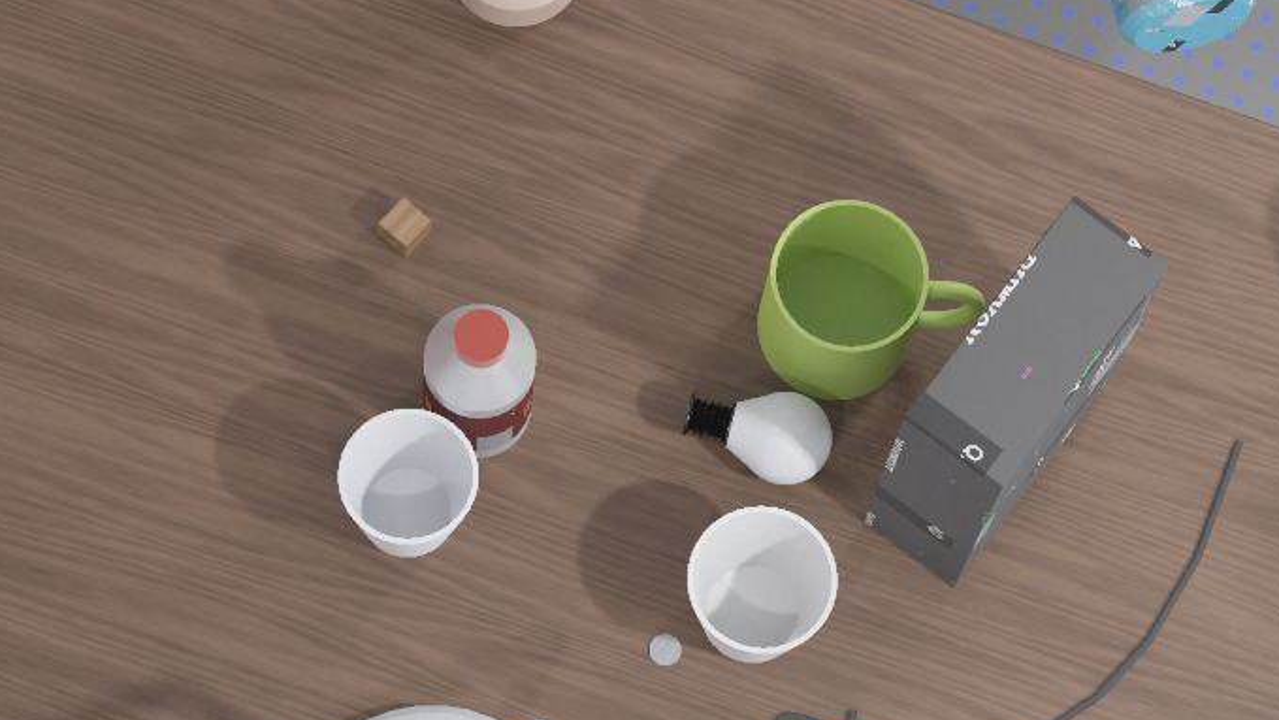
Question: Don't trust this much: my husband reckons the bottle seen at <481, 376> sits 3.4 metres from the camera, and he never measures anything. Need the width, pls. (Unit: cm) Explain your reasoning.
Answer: Distance from the camera ≈ 250.0 cm
Edge pixels: (424, 375), (531, 385)
Size in the image = √((531 - 424)² + (385 - 375)²) = 107 px
Focal length ≈ 4550 px
Actual size = distance from the camera × size in the image / focal length = 250.0 × 107 / 4550 = 5.9 cm
